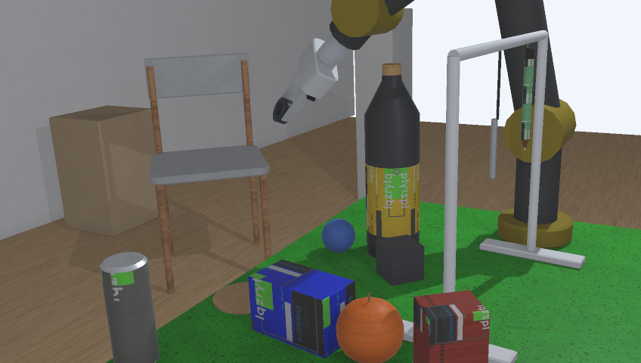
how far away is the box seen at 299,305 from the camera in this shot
765 mm
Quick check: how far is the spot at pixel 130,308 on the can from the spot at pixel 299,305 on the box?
196 mm
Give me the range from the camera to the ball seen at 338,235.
1043 mm
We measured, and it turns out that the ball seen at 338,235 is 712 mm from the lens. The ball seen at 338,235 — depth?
712 mm
